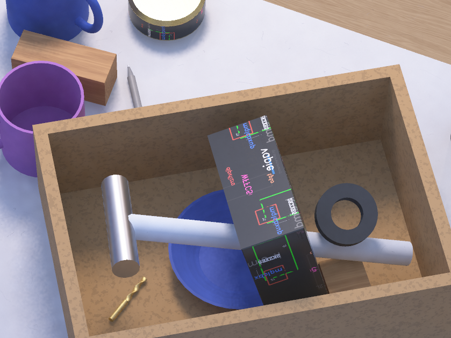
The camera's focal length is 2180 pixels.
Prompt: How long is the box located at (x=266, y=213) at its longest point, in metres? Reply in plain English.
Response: close to 0.19 meters

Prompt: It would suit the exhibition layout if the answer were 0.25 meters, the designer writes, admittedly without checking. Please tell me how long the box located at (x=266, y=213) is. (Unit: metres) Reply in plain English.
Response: Roughly 0.19 meters at its longest.

